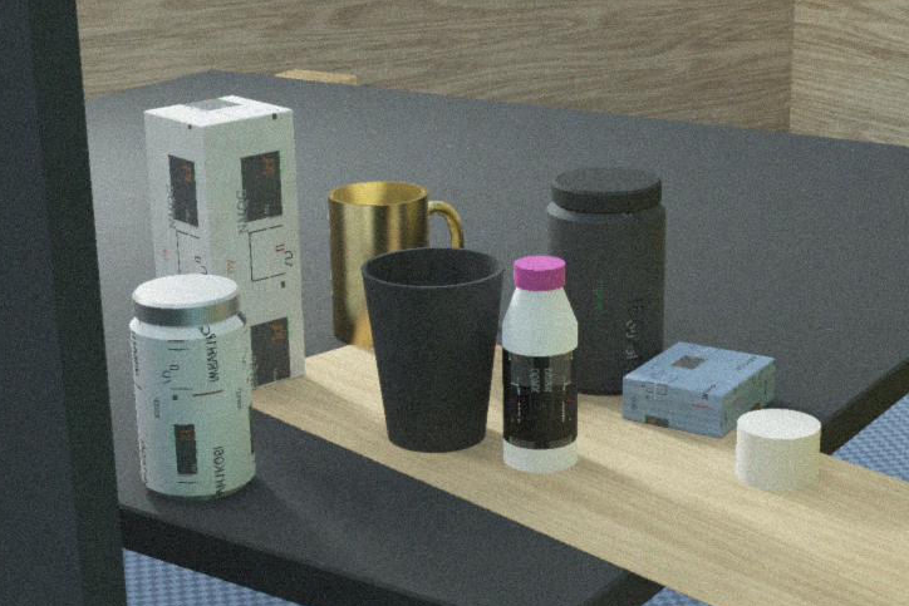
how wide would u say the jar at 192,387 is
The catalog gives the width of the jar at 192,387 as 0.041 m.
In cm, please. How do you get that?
Real span = 4.1 cm (given)
So the width is 4.1 cm.
